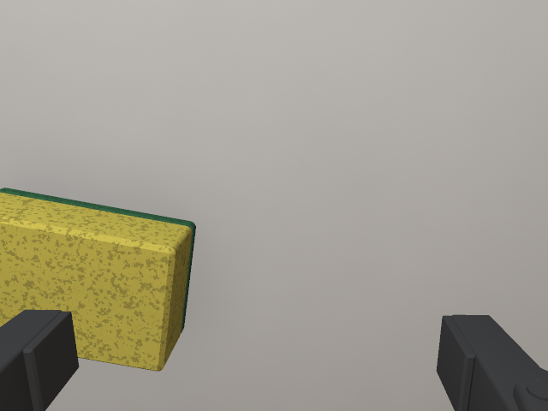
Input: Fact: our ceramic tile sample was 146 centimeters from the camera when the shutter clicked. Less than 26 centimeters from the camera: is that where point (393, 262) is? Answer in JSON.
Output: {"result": true}
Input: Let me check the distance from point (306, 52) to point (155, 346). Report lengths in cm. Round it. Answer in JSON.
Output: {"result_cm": 14}
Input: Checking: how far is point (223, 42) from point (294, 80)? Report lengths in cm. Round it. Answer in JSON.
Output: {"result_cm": 3}
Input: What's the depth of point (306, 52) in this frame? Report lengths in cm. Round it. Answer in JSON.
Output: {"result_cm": 19}
